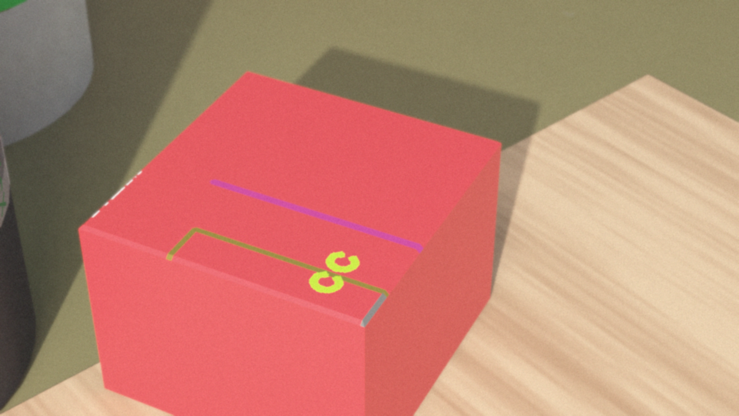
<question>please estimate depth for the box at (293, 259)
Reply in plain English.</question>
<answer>I'd say 27.2 cm.</answer>
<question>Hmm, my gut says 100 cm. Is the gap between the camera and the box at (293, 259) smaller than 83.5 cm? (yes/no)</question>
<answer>yes</answer>
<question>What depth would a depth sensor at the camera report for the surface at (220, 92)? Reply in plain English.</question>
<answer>Its depth is about 40.7 cm.</answer>
